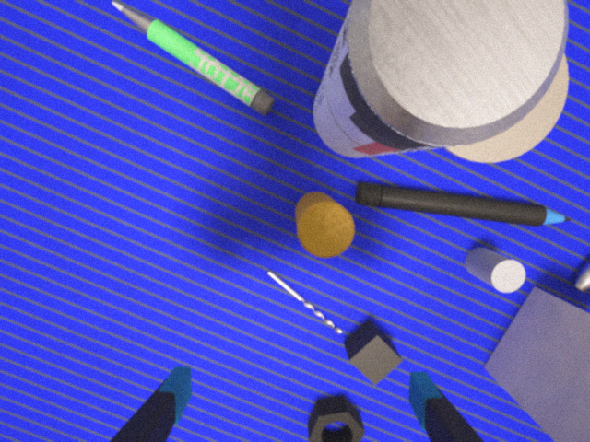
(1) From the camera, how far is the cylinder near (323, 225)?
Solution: 15.8 cm.
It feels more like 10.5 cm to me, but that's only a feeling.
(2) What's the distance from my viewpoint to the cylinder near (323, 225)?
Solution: 15.8 cm.
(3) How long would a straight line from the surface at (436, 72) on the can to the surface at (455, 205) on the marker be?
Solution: 14.3 cm.
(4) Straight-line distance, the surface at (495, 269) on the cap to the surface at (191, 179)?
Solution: 18.5 cm.
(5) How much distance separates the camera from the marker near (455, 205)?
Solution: 20.8 cm.
